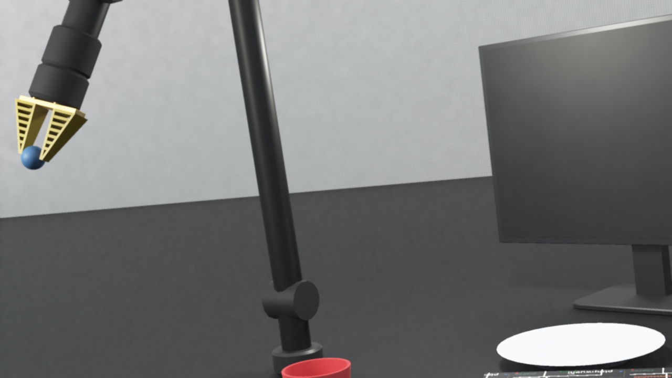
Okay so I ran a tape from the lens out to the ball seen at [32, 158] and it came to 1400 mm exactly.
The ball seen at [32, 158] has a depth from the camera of 1400 mm.
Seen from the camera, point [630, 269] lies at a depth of 2401 mm.
